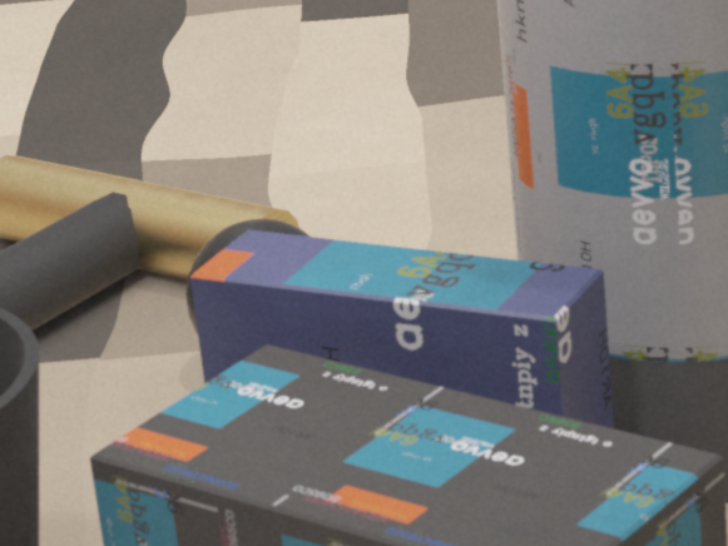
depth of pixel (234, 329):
66 centimetres.
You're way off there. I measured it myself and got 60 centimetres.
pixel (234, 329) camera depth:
60 centimetres.
